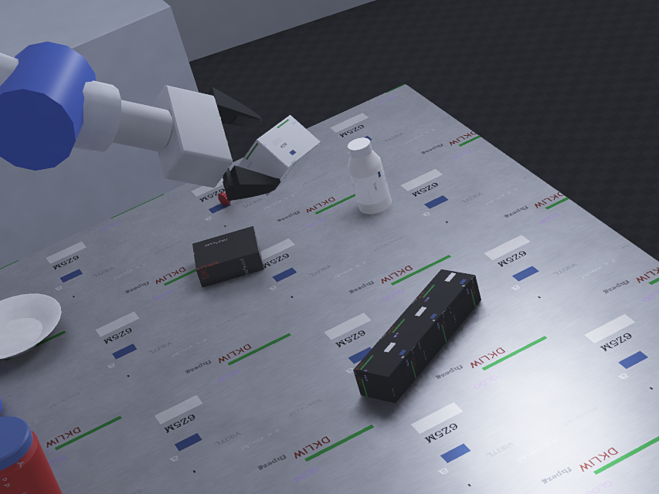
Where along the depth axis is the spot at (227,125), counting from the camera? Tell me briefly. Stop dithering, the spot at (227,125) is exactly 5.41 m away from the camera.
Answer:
The stated value is 5.41 m.
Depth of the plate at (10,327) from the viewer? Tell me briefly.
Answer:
That's 2.62 m.
